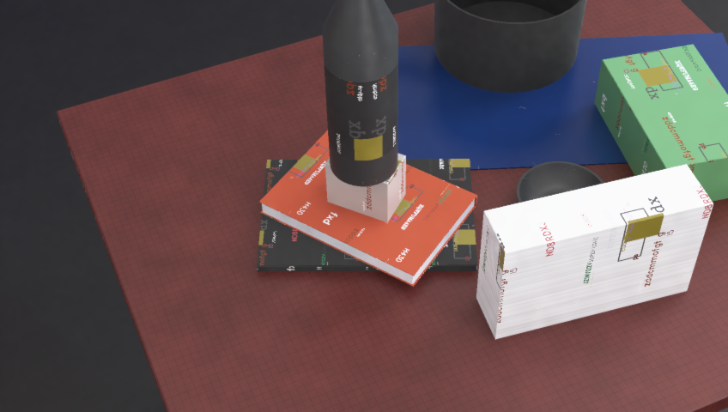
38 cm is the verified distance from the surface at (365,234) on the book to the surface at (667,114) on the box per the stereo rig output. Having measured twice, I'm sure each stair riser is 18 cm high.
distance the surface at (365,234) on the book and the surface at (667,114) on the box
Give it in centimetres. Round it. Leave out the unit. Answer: 38
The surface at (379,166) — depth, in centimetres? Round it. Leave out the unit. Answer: 119
